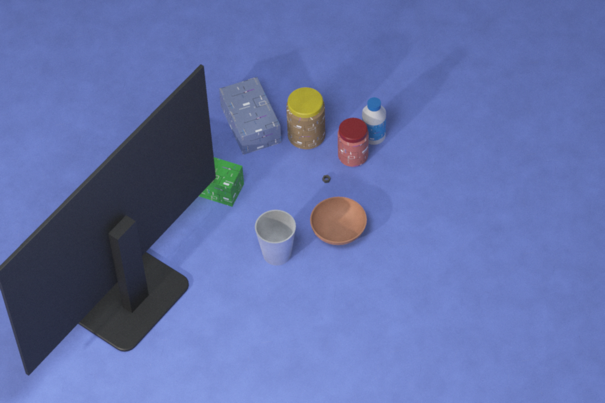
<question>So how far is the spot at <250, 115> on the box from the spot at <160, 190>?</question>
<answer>approximately 0.41 m</answer>
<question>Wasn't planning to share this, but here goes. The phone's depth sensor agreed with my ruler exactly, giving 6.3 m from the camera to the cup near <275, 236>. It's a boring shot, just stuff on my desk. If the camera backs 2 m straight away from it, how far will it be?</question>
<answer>8.3 m</answer>
